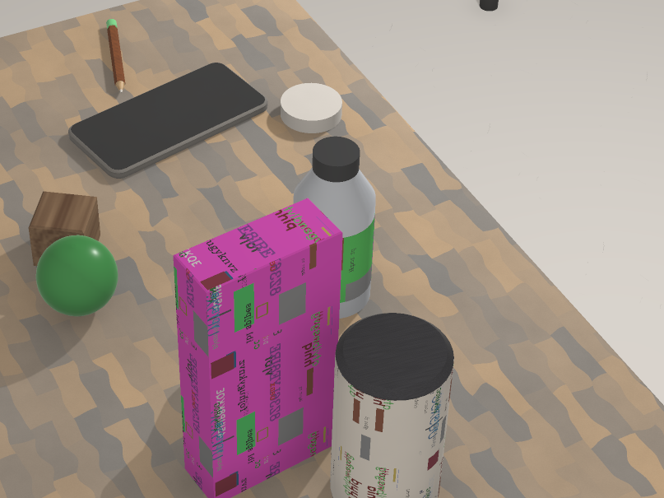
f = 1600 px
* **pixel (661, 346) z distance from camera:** 1902 millimeters
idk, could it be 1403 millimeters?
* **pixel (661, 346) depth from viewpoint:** 1902 millimeters
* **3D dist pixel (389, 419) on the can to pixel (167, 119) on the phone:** 418 millimeters
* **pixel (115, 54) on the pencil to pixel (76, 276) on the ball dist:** 296 millimeters
